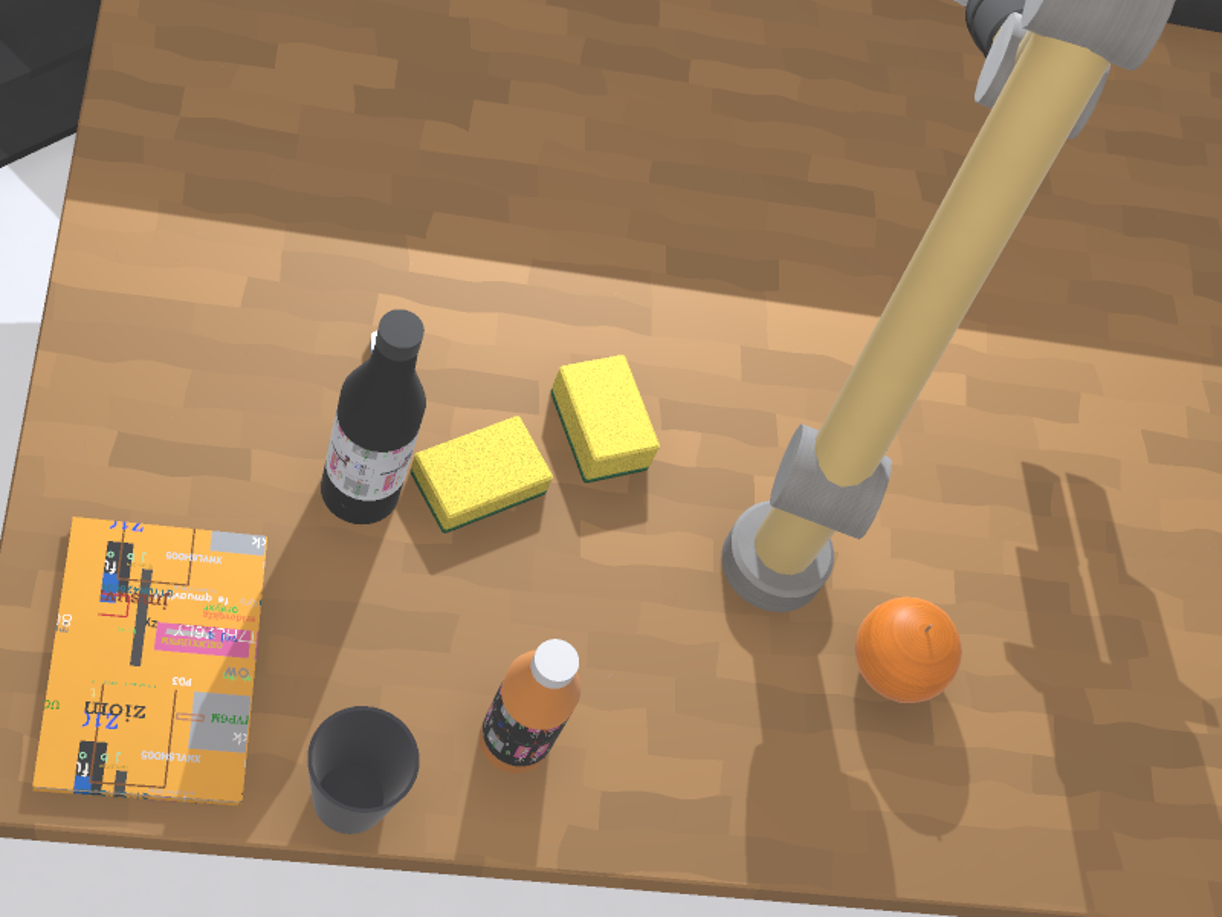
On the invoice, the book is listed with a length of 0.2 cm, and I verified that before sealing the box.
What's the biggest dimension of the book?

0.2 cm can't be right. It looks like about 0.2 m.

